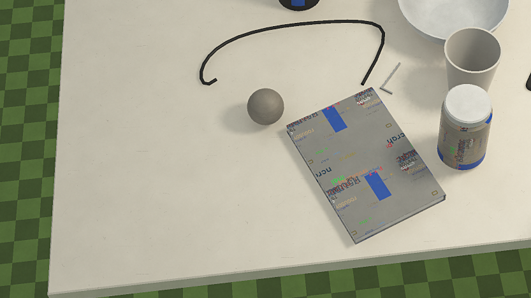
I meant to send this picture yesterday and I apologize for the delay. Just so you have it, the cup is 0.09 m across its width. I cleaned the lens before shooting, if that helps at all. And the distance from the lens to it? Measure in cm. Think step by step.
True size = 9.0 cm (given)
Edge pixels: (445, 58), (499, 60)
Size in the image = √((499 - 445)² + (60 - 58)²) = 54 px
Focal length ≈ 1050 px
Distance from the camera = focal length · true size / size in the image = 1050 · 9.0 / 54 = 175.0 cm
